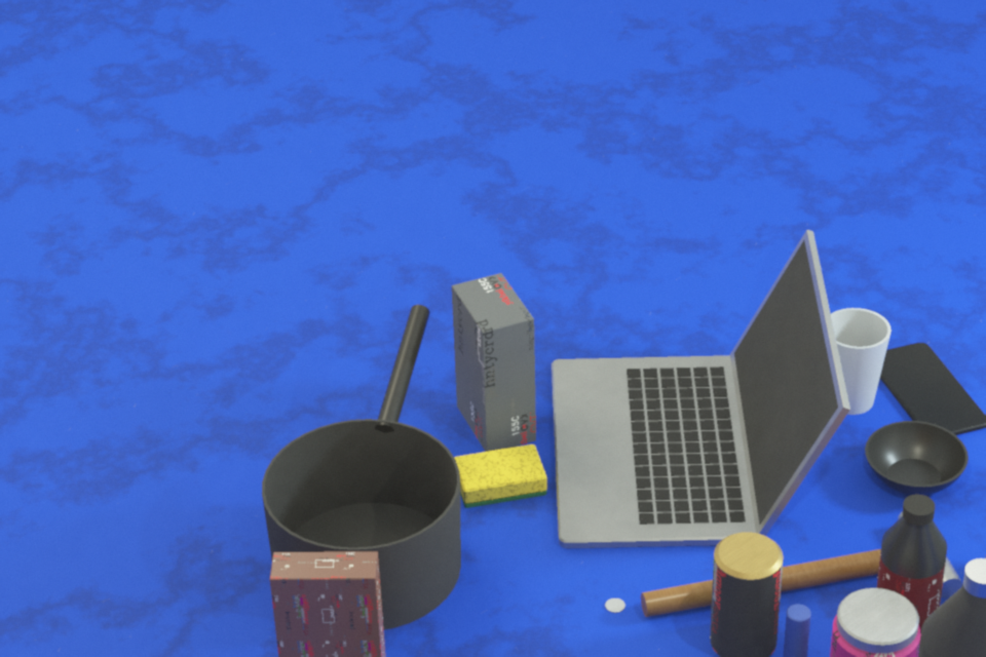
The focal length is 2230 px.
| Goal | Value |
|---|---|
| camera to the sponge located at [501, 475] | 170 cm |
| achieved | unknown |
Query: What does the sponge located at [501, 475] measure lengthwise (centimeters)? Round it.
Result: Around 9 cm.
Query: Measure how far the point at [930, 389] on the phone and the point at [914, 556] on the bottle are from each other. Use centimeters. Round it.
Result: Around 42 cm.
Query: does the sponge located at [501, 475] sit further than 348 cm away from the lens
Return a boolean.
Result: False
